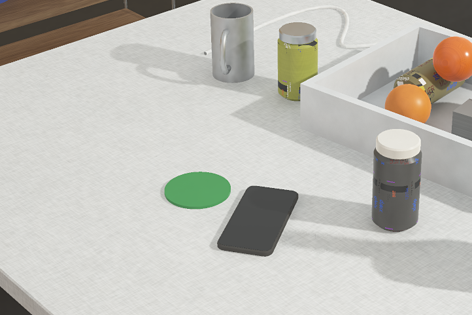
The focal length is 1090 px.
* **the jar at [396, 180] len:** 13 cm.
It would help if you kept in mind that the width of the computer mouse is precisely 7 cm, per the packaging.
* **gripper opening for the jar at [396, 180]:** 6 cm.
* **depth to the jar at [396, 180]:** 135 cm.
